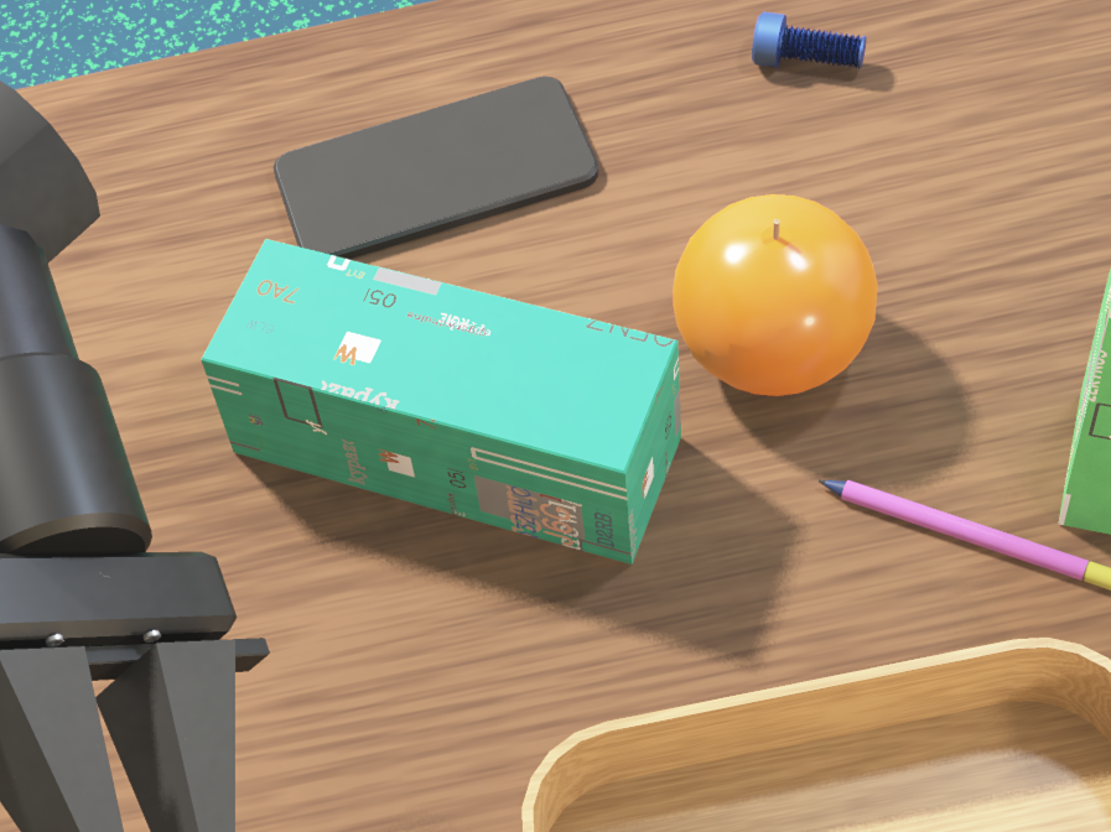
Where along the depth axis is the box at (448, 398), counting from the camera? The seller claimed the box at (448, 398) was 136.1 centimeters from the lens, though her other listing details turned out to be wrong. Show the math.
Physical span ~ 19.2 cm
Edge pixels: (217, 329), (672, 457)
Span in the image = sqrt((672 - 217)**2 + (457 - 329)**2) = 473 px
Focal length ~ 2140 px
Depth = focal length * physical span / span in the image = 2140 * 19.2 / 473 = 86.9 cm
